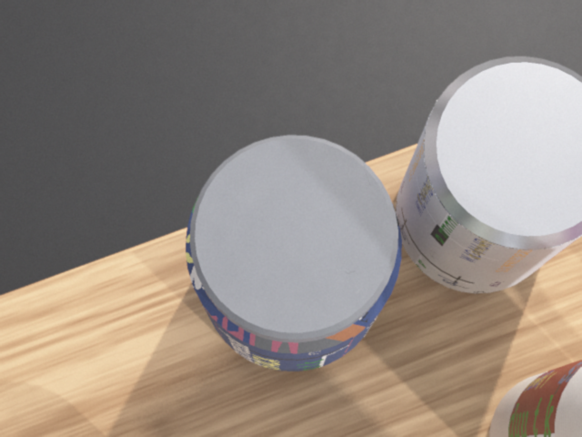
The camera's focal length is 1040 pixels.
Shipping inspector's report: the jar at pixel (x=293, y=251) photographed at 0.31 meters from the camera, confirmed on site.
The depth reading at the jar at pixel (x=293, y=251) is 0.31 meters.
